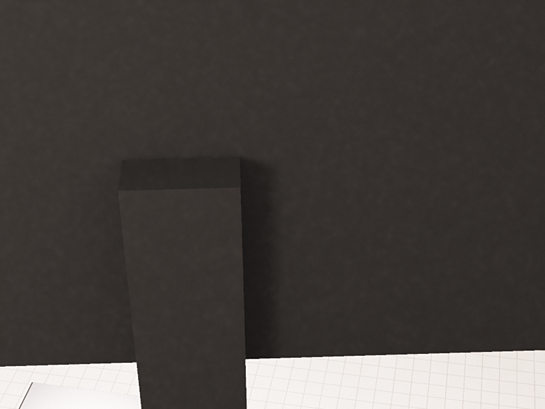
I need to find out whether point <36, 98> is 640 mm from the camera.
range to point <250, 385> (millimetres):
1900
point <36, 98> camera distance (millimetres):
498
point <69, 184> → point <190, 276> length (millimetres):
72
